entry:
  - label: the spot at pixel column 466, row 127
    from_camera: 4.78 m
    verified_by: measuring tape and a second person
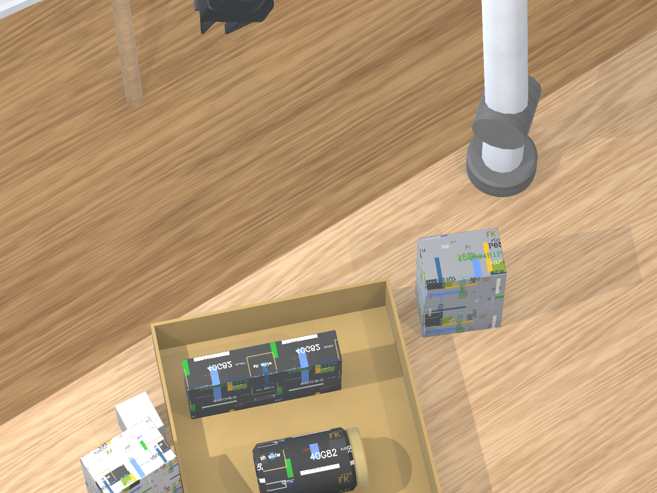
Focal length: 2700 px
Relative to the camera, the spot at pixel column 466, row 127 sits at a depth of 4.78 m.
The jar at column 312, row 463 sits 3.46 m from the camera.
